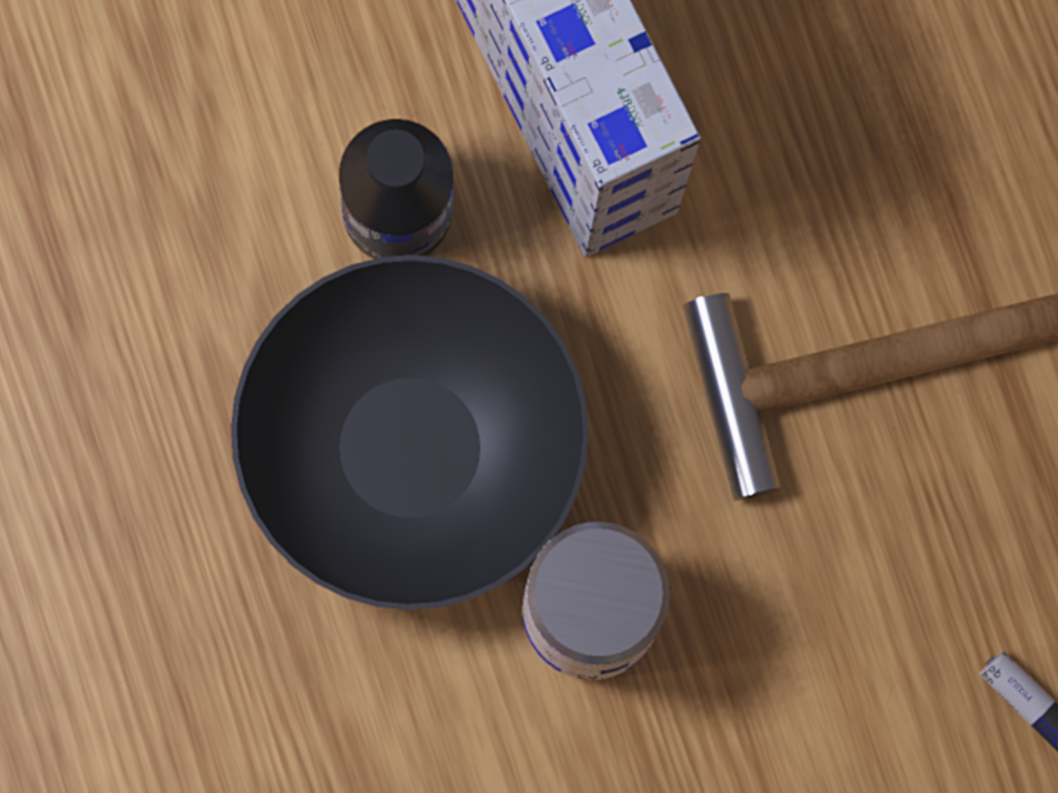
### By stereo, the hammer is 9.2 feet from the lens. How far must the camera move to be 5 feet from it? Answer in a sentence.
That would be 4.2 feet.

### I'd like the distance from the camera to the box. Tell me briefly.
8.6 feet from the camera.

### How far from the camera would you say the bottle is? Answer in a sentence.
It's 8.8 feet away.

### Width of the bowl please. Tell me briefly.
0.7 feet

